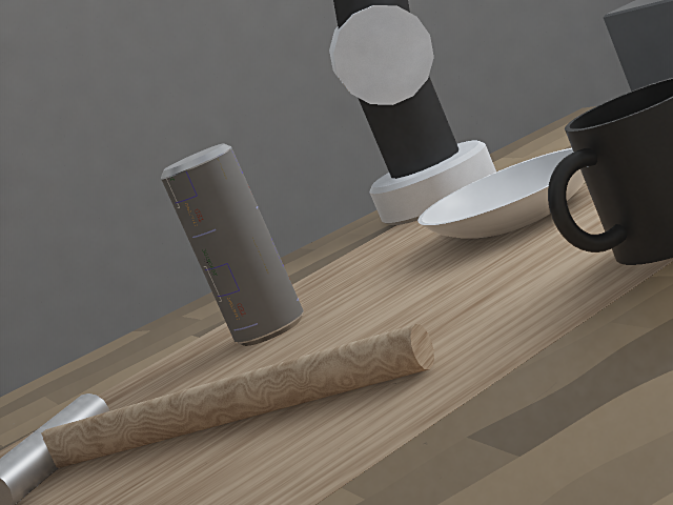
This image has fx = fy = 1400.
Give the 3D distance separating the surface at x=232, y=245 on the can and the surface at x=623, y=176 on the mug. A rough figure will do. 12 inches
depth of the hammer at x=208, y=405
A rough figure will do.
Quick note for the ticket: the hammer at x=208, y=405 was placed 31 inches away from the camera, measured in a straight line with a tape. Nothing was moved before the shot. 31 inches
